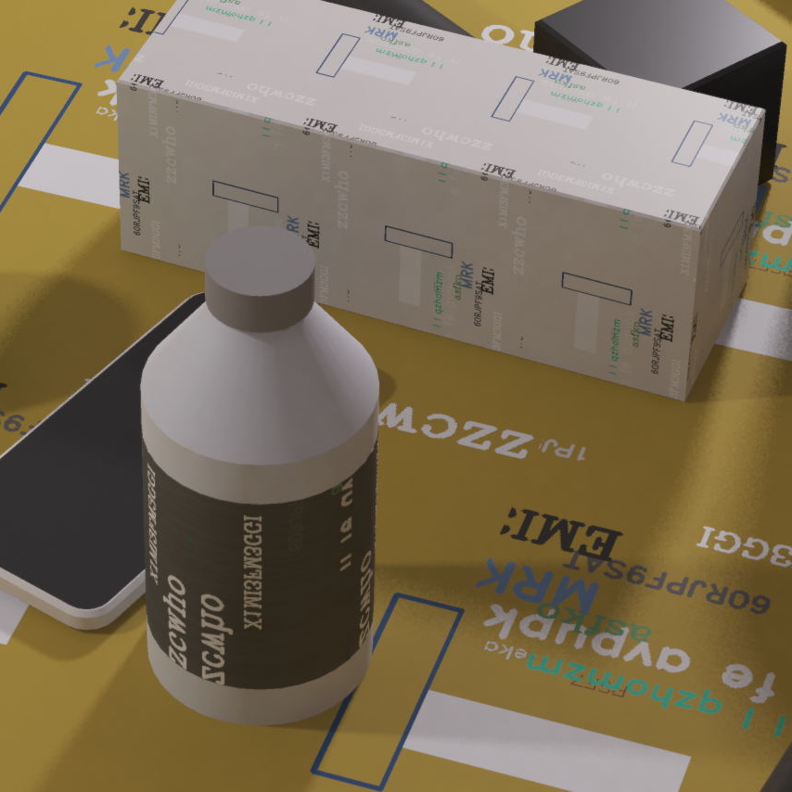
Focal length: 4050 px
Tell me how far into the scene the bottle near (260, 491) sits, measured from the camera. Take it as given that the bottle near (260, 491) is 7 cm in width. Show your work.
Physical size: about 7.0 cm (your figure)
Endpoints: (143, 475), (376, 475)
Size in the image = 376 - 143 = 233 px
Distance = focal length * physical size / size in the image = 4050 * 7.0 / 233 = 121.7 cm
